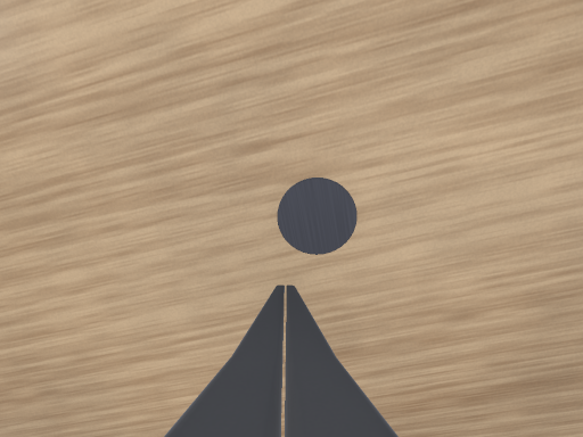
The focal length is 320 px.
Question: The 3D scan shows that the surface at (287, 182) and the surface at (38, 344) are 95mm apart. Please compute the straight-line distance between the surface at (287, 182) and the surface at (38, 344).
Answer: 95mm

